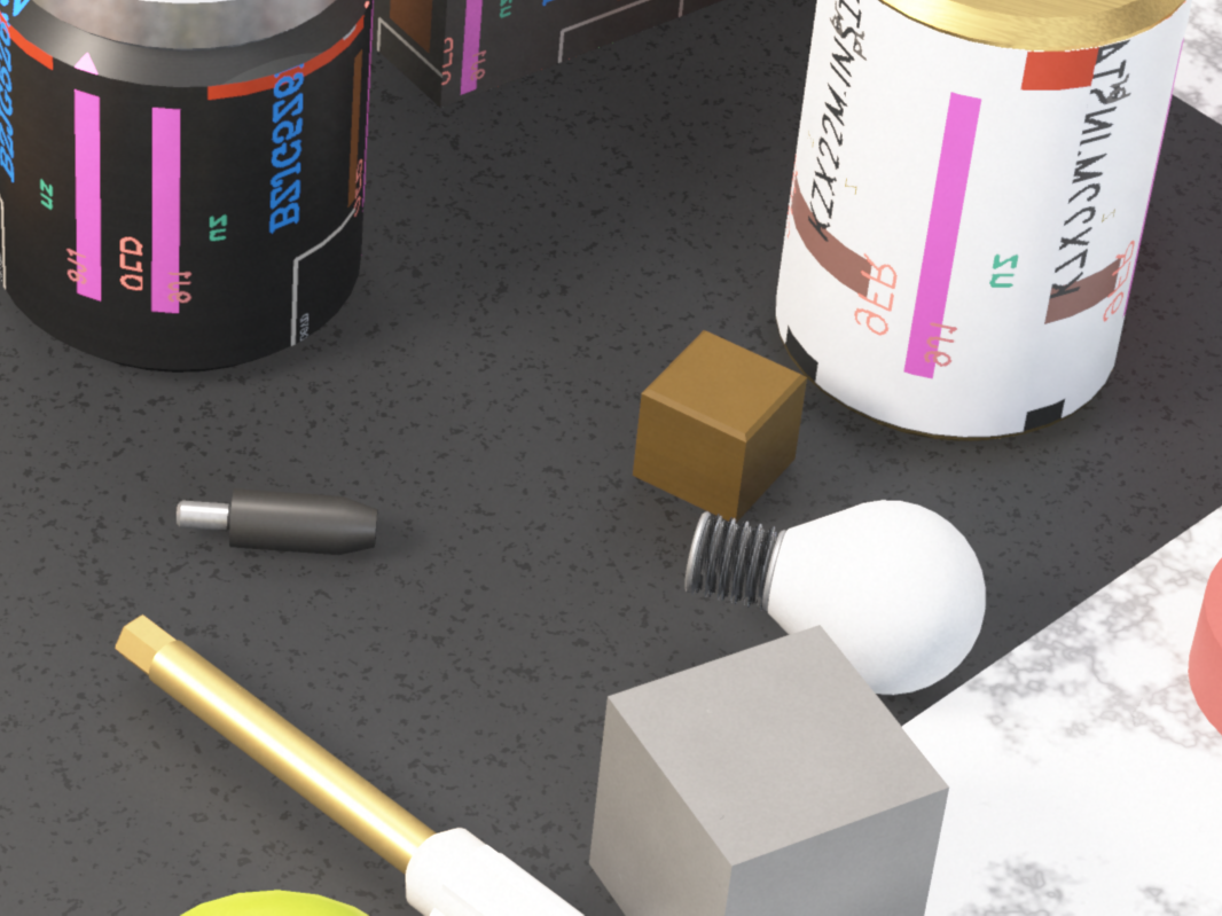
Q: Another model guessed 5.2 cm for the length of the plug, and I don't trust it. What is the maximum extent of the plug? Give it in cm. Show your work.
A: Depth ≈ 80.8 cm
Endpoints: (176, 513), (376, 528)
Apparent size = √((376 − 176)² + (528 − 513)²) = 201 px
Focal length ≈ 4040 px
Real size = depth × apparent size / focal length = 80.8 × 201 / 4040 = 4.0 cm
